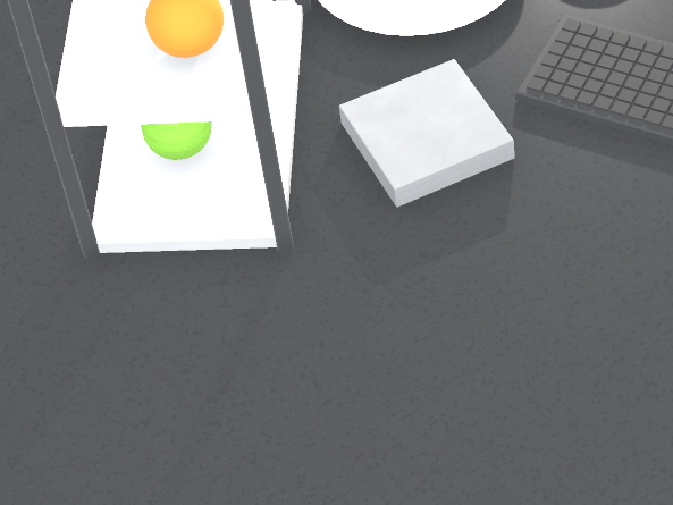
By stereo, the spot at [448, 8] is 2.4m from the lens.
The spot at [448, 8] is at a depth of 2.4m.
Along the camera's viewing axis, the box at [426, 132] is 2.3m out.
